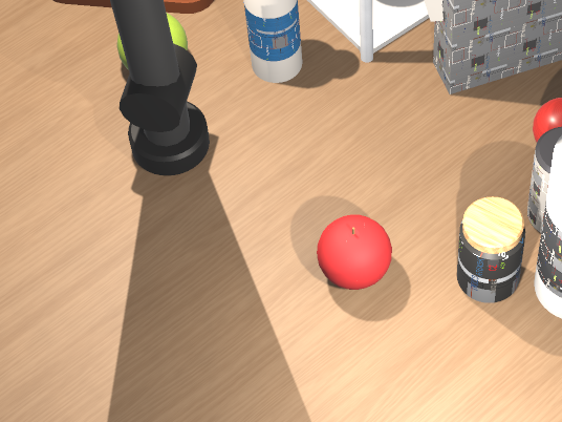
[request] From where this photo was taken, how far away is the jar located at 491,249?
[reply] 147 cm.
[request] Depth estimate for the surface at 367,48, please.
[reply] 173 cm.
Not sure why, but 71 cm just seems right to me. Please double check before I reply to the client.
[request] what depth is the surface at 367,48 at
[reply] 173 cm.
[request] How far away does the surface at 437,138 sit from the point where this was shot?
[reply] 168 cm.
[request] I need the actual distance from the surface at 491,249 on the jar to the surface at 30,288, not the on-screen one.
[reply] 50 cm.
